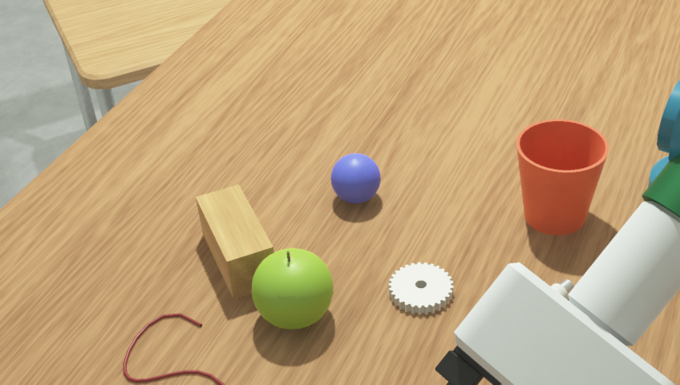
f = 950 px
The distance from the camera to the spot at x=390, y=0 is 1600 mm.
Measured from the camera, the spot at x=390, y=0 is 1600 mm away.
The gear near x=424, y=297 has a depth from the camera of 1034 mm.
